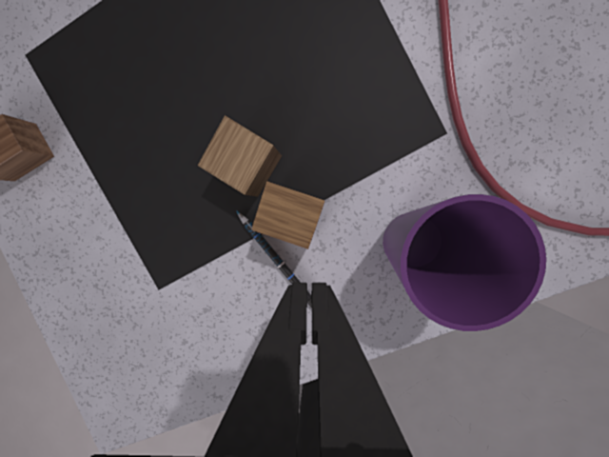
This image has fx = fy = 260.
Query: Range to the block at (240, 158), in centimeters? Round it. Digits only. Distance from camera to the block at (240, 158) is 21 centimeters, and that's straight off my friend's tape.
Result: 21
